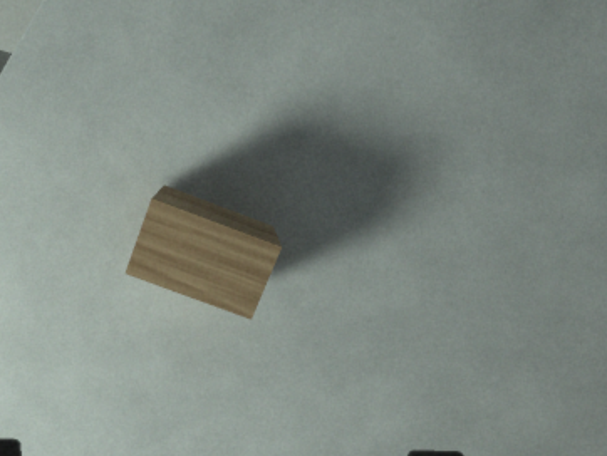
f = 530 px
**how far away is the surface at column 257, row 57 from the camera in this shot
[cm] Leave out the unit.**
32.3

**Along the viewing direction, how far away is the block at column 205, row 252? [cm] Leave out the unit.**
28.5

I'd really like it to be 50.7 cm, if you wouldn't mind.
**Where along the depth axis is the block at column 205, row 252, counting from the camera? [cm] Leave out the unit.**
28.5

